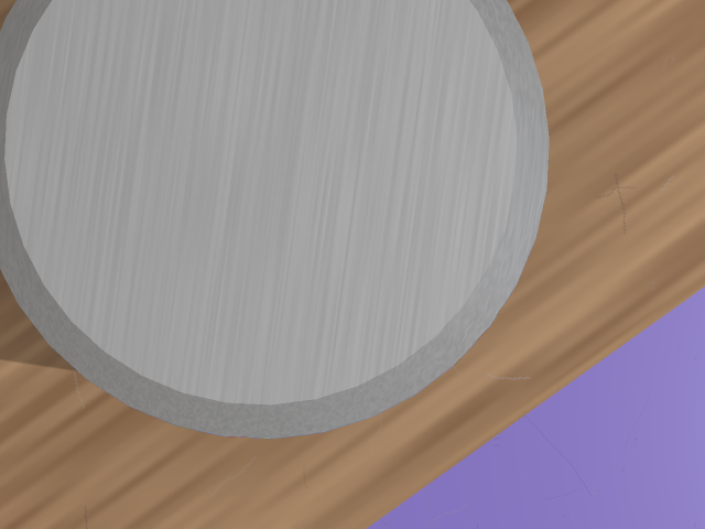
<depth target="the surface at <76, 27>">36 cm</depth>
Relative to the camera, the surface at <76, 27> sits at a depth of 36 cm.
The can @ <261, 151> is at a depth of 36 cm.
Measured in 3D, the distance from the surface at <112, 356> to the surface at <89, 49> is 4.4 cm.
